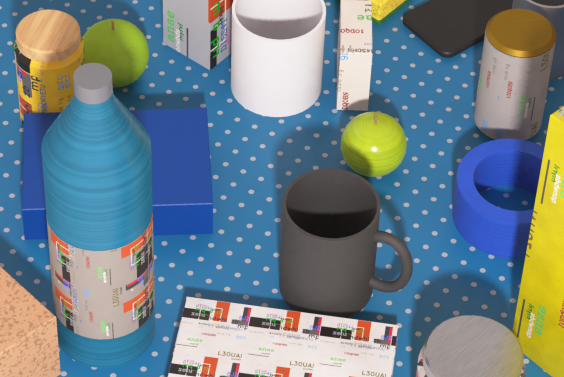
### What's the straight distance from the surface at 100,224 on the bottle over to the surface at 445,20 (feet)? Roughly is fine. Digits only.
2

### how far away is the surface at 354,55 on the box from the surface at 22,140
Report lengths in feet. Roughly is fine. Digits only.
1

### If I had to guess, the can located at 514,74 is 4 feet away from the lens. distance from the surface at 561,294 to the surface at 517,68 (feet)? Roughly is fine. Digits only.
1

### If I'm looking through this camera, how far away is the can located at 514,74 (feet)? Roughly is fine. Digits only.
6

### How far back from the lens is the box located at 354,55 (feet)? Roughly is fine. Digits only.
7

